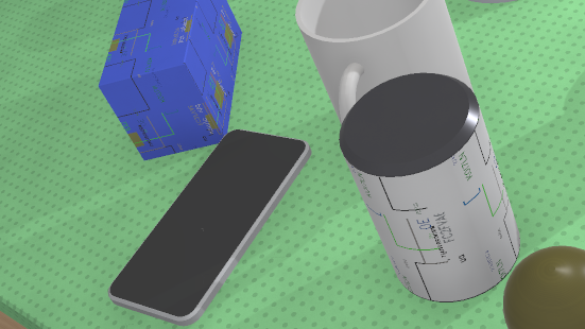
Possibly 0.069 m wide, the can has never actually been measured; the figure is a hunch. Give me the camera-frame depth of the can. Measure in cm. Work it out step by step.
Real size ≈ 7.0 cm
Edge pixels: (371, 215), (495, 160)
Size in the image = √((495 − 371)² + (215 − 160)²) = 136 px
Focal length ≈ 1020 px
Distance from the camera = focal length × real size ÷ size in the image = 1020 × 7.0 ÷ 136 = 52.5 cm
